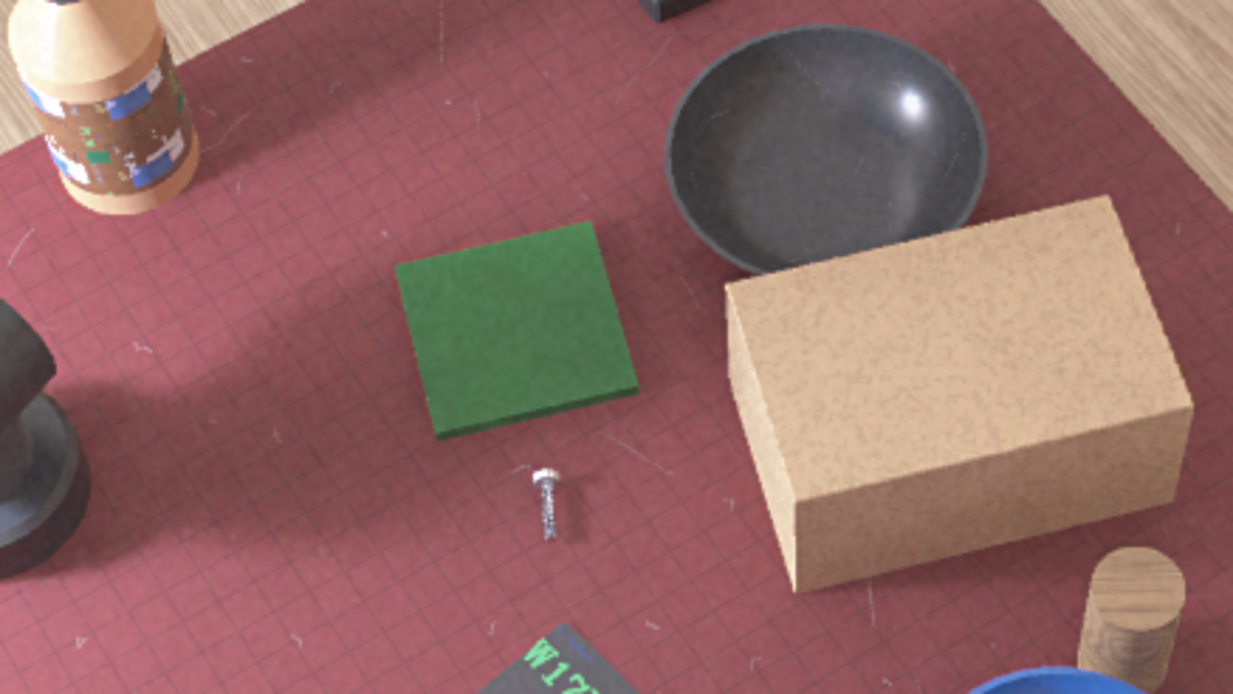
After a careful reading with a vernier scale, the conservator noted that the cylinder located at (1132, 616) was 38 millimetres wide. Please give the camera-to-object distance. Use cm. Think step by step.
Physical span = 3.8 cm (given)
Endpoints: (1088, 605), (1175, 627)
Apparent span = √((1175 - 1088)² + (627 - 605)²) = 90 px
Focal length ≈ 2820 px
Depth = focal length × physical span / apparent span = 2820 × 3.8 / 90 = 119.1 cm
